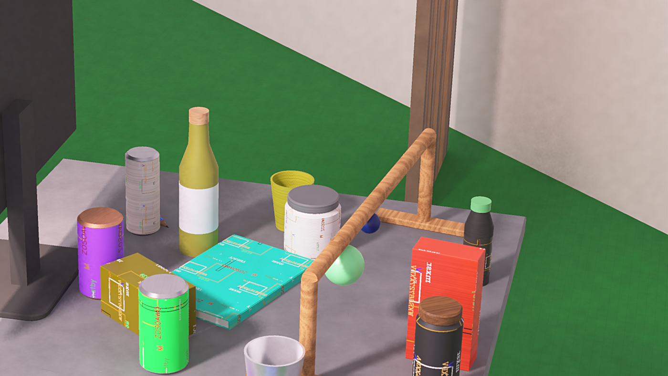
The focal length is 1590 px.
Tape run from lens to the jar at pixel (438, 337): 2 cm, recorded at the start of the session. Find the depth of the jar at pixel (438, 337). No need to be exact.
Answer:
It looks closer to 2 metres, so I'd double-check that 2 cm.
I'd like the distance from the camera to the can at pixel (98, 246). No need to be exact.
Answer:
2.3 metres
